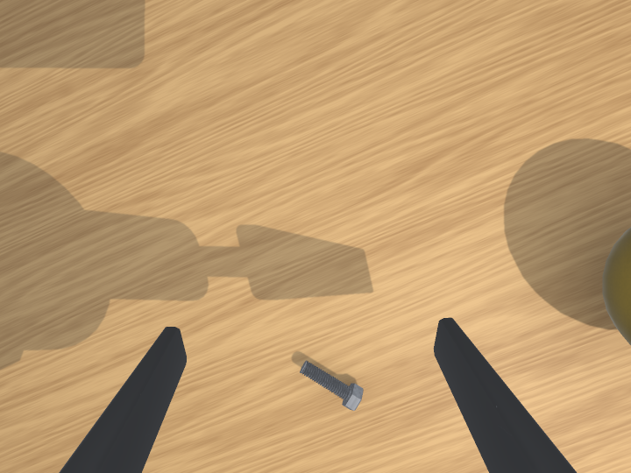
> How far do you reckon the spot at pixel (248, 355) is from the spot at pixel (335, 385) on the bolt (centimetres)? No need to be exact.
4 centimetres
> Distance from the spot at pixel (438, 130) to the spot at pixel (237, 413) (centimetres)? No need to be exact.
15 centimetres
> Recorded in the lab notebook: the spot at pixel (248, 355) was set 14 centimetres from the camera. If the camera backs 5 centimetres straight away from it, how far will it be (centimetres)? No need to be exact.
19 centimetres
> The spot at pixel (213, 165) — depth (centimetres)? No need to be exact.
14 centimetres
